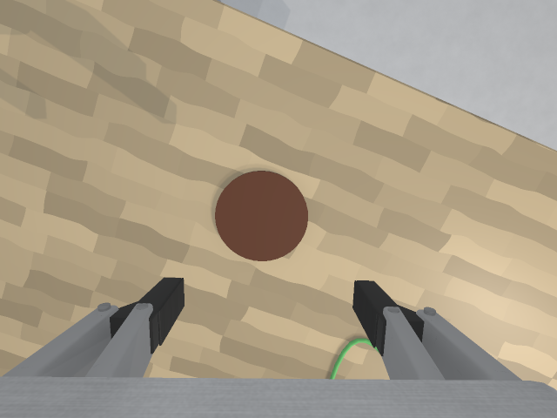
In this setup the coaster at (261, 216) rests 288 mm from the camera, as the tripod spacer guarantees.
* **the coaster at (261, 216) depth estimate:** 288 mm
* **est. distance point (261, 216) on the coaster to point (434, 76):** 958 mm
